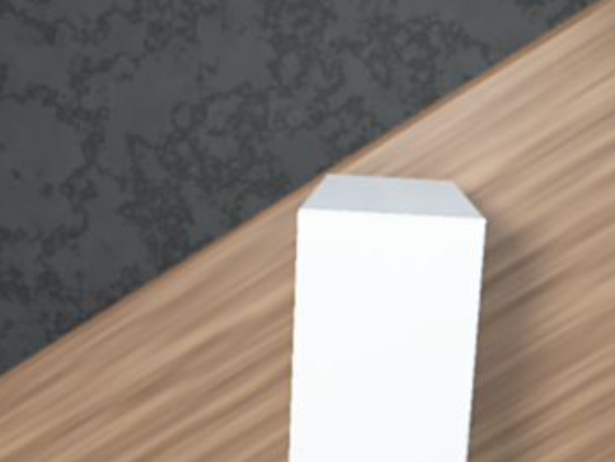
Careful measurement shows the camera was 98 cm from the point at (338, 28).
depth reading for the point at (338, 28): 98 cm
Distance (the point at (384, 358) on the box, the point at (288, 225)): 9.5 cm
